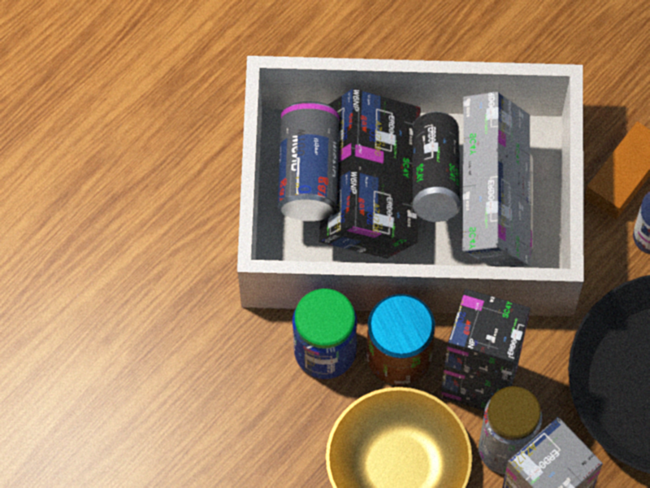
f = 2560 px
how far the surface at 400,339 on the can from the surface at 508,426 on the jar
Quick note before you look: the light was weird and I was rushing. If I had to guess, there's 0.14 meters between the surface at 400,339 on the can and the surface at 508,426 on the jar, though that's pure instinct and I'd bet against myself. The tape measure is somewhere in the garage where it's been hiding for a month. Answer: Roughly 0.16 meters.
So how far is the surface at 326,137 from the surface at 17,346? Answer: They're about 0.43 meters apart.
